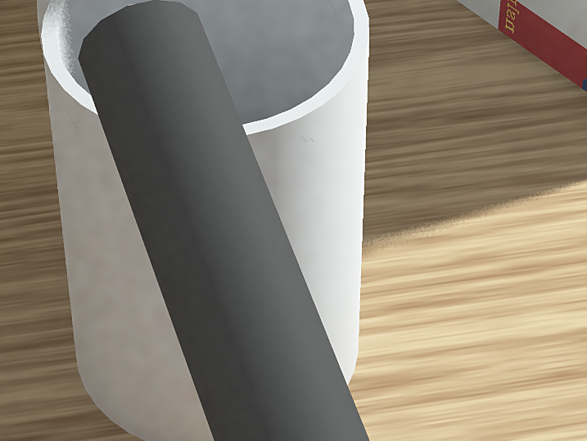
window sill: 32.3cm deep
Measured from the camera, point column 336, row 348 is 46.3cm away.
